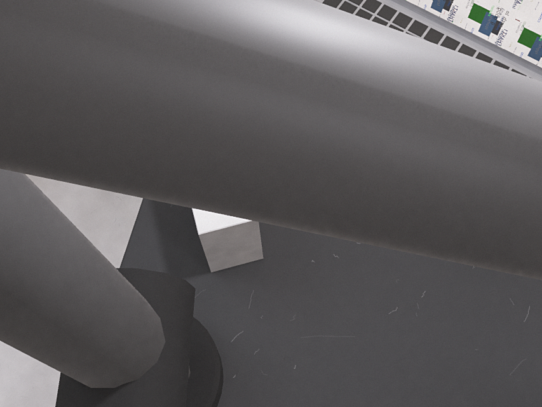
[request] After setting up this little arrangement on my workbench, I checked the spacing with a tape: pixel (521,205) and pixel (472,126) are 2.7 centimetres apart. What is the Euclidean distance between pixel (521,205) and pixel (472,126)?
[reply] 2.7 centimetres
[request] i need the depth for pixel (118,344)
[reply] roughly 35.9 centimetres
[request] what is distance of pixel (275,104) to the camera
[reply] roughly 15.7 centimetres
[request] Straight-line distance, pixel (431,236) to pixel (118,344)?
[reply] roughly 21.4 centimetres
